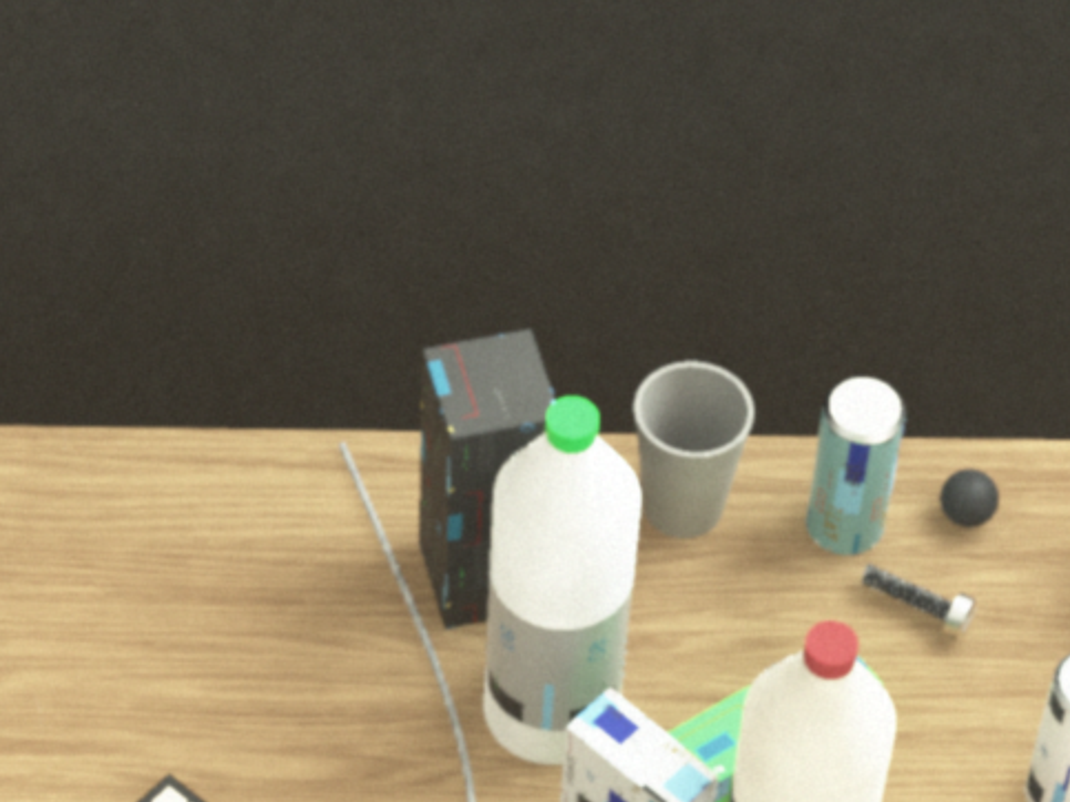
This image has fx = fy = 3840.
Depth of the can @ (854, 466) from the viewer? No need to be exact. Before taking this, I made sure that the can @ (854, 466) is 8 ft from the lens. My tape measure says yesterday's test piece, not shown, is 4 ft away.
8 ft
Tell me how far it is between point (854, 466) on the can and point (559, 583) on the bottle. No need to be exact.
1 ft
